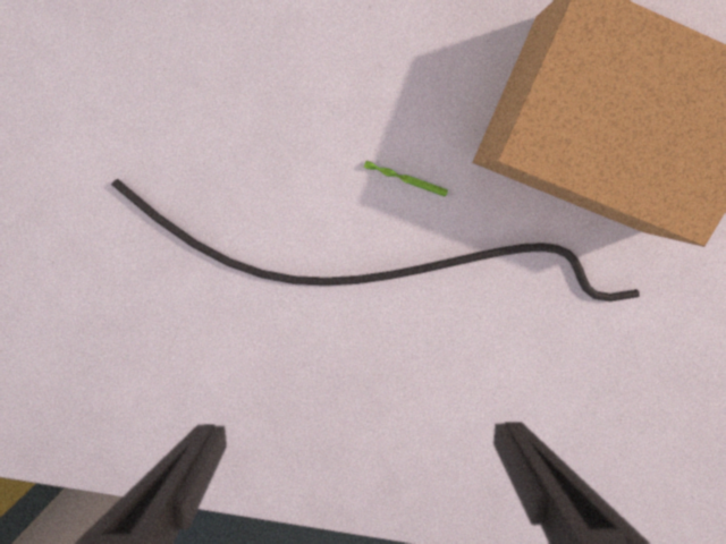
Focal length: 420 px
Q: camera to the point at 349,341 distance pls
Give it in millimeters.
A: 308 millimeters
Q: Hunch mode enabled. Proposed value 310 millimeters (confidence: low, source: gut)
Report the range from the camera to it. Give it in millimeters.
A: 308 millimeters
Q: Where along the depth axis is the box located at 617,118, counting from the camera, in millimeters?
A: 216 millimeters
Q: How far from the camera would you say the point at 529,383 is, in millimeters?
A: 314 millimeters
